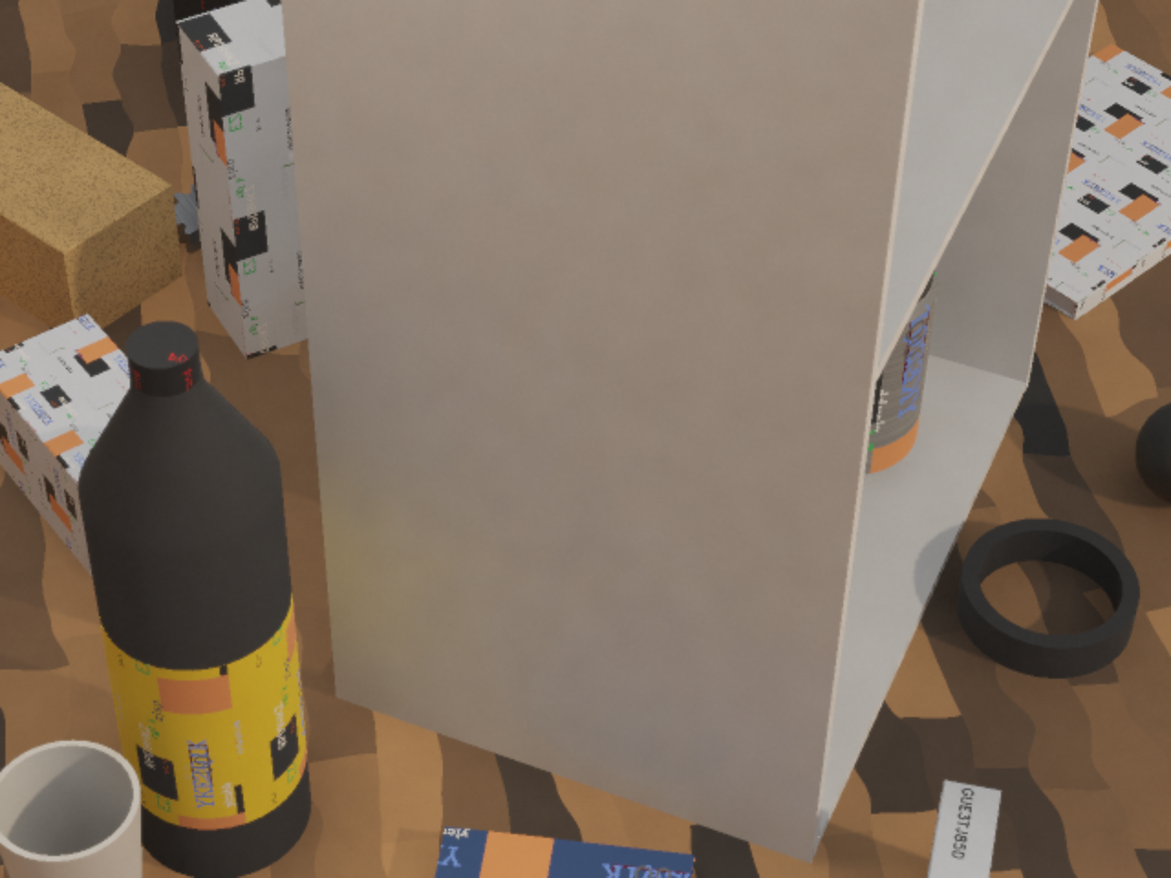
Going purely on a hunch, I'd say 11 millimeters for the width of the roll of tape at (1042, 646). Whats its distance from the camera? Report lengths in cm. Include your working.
Actual span ≈ 9.2 cm
Edges: (960, 576), (1132, 619)
Span in pixels = √((1132 - 960)² + (619 - 576)²) = 177 px
Focal length ≈ 2600 px
Distance from the camera = focal length × actual span / span in pixels = 2600 × 9.2 / 177 = 135.1 cm
